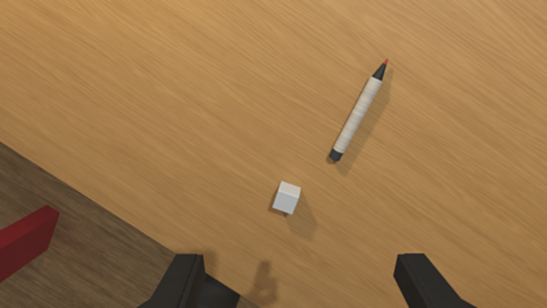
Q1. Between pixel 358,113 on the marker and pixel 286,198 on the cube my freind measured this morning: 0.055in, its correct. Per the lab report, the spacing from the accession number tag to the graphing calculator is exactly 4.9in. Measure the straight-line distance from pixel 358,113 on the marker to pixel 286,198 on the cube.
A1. About 5.6in, going by the photo. Is 0.055in a typo?

